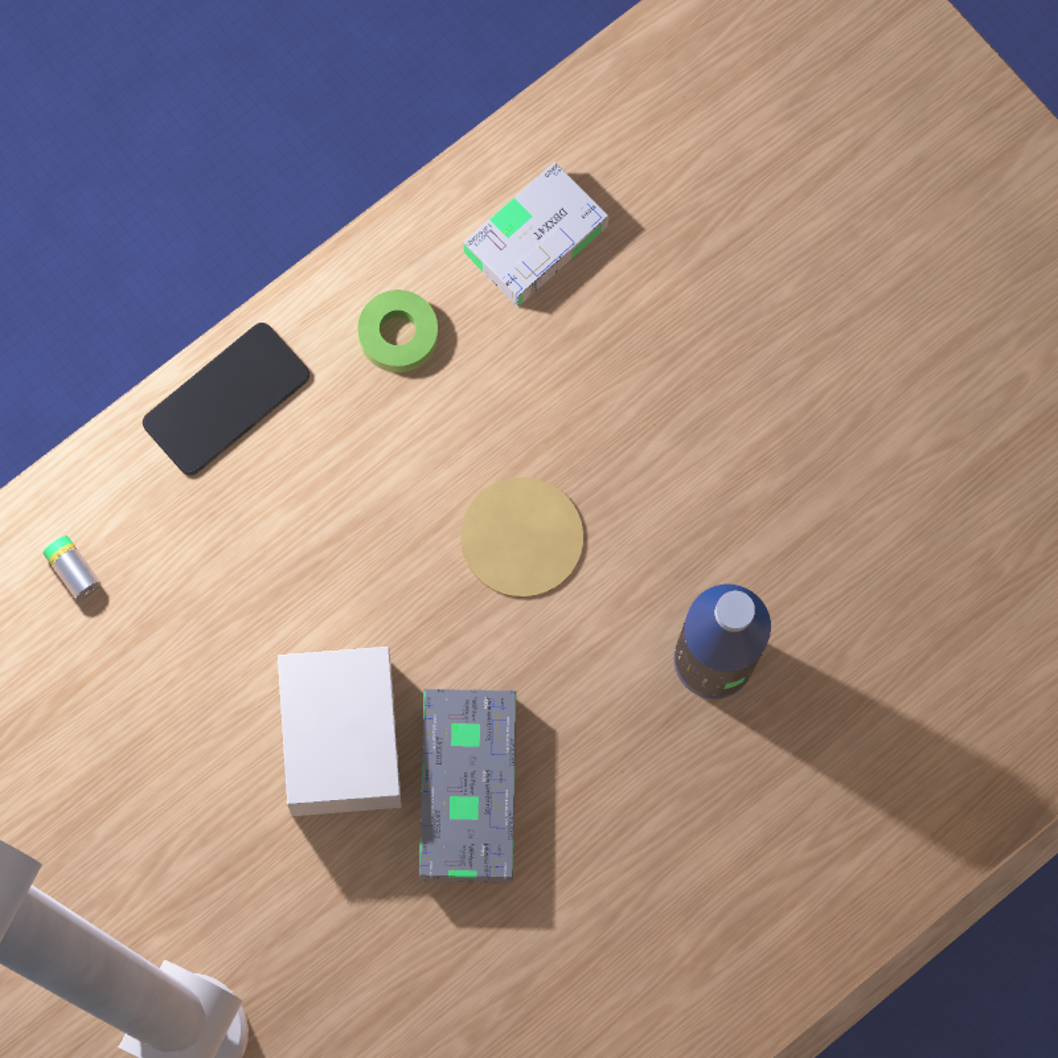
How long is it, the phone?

It comes to about 0.14 metres.

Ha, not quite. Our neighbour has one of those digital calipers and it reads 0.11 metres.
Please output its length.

Using the given value, 0.11 metres.

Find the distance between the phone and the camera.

The depth is 1.95 metres.

